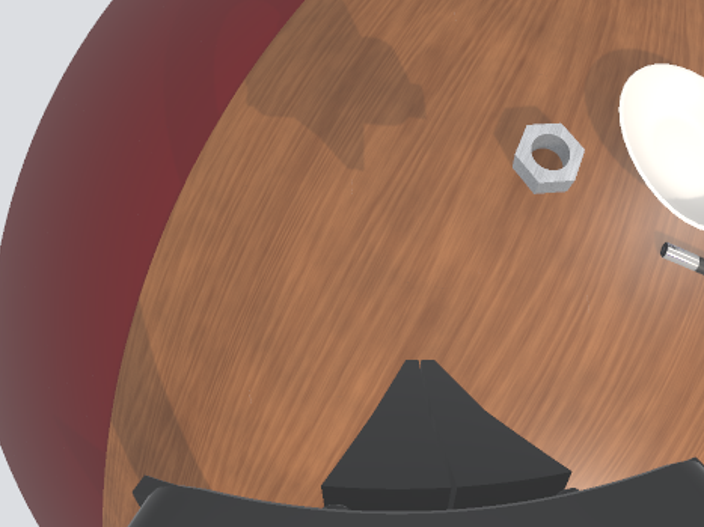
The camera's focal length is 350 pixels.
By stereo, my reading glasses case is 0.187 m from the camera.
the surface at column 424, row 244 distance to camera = 0.211 m
